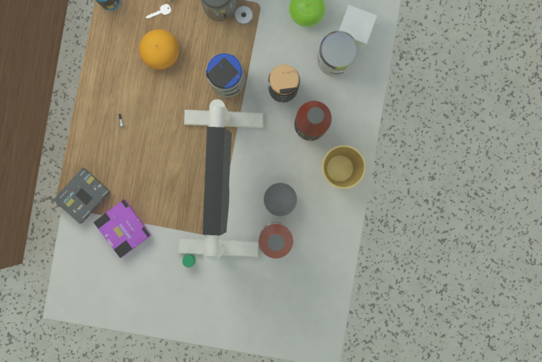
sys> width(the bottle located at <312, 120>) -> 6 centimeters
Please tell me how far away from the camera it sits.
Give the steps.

Physical span = 6.0 cm (from the question)
Edge pixels: (297, 113), (328, 128)
Apparent span = √((328 − 297)² + (128 − 113)²) = 34 px
Focal length ≈ 870 px
Distance = focal length × physical span / apparent span = 870 × 6.0 / 34 = 153.5 cm
